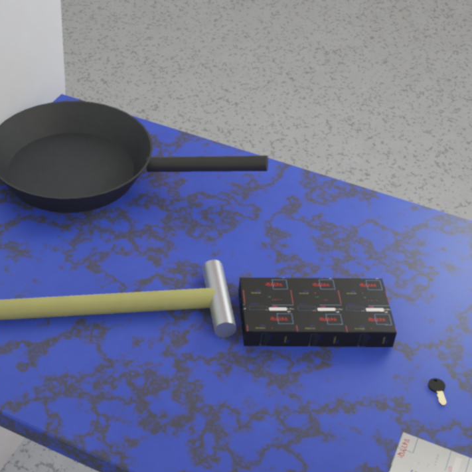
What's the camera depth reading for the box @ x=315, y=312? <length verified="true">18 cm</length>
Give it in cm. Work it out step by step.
Real size ~ 18.0 cm (given)
Edge pixels: (240, 311), (391, 312)
Size in the image = sqrt((391 - 240)**2 + (312 - 311)**2) = 151 px
Focal length ~ 920 px
Depth = focal length * real size / size in the image = 920 * 18.0 / 151 = 109.7 cm
